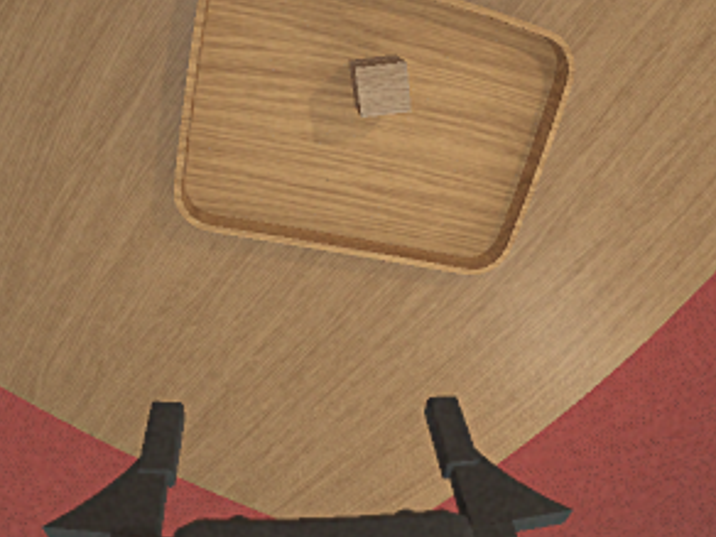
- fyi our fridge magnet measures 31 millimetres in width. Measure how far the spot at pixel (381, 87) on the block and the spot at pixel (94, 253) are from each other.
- Approximately 283 millimetres.
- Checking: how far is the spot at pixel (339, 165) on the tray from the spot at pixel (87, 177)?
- 208 millimetres
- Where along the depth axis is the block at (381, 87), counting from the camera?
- I'd say 356 millimetres.
